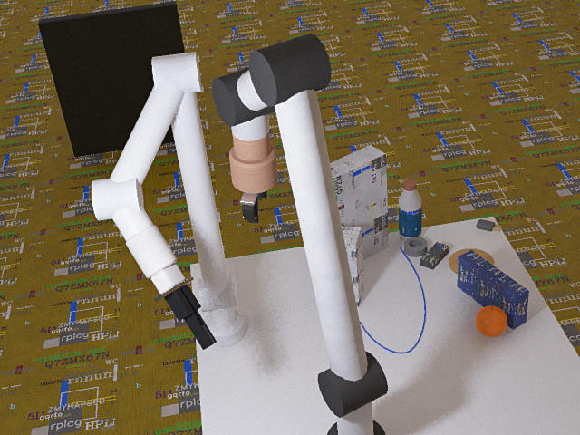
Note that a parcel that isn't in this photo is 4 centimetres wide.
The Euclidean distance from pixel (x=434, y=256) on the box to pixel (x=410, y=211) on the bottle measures 12 centimetres.
